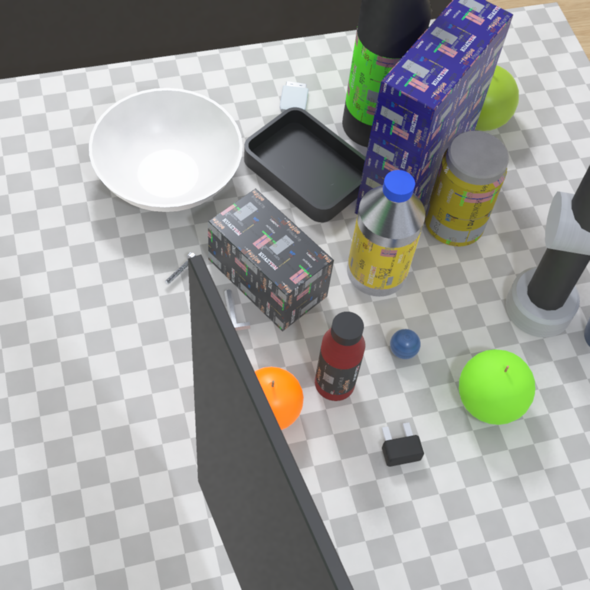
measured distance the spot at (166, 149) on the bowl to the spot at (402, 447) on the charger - 45.3 centimetres
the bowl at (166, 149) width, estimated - 16.9 centimetres
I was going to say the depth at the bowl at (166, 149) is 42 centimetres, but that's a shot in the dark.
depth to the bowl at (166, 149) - 116.5 centimetres
